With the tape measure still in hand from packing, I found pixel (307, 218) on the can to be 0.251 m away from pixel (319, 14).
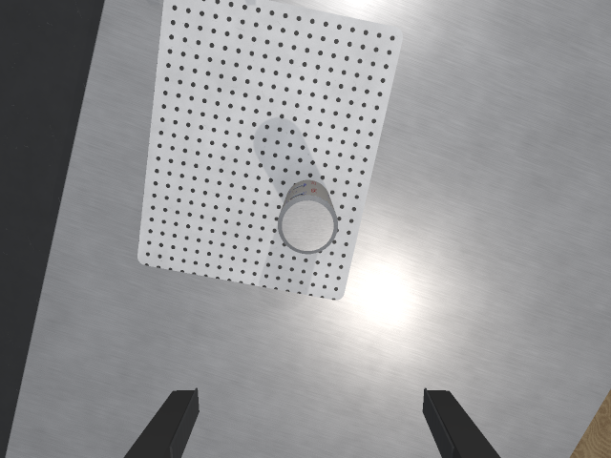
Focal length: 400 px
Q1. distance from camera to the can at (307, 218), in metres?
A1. about 0.363 m

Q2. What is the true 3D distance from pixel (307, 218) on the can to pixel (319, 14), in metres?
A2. 0.251 m

